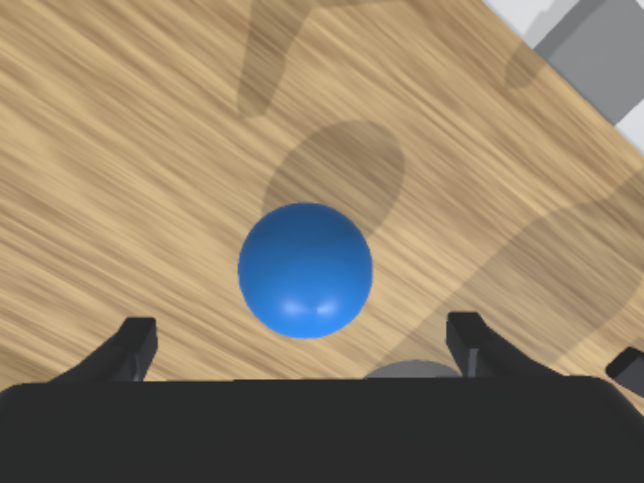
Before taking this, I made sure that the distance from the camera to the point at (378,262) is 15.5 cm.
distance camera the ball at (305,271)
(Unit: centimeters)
11.6 cm
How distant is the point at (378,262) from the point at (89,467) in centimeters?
11.3 cm
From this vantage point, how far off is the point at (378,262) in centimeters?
15.5 cm
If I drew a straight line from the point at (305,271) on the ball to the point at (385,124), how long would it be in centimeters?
4.5 cm
